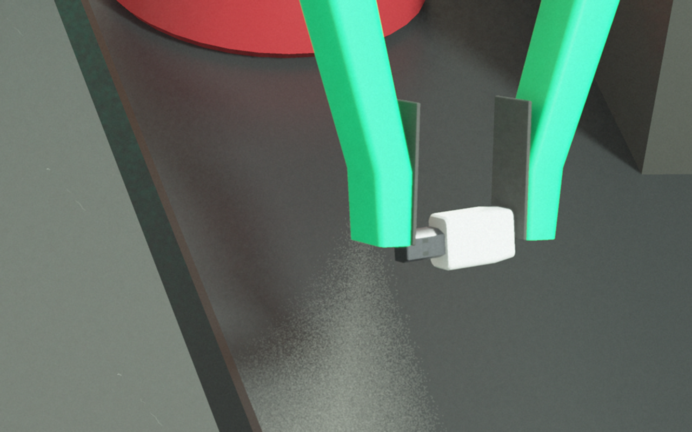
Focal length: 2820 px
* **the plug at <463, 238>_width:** 1.6 cm
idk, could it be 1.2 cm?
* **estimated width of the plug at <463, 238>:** 1.6 cm
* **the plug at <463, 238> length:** 3.4 cm
